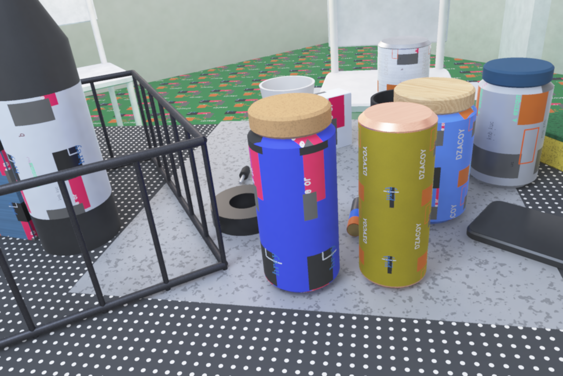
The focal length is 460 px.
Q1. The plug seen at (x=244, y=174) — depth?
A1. Approximately 0.542 m.

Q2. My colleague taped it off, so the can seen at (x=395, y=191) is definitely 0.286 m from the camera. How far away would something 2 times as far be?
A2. 0.572 m.

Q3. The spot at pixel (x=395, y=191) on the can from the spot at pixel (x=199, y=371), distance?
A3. Approximately 0.161 m.

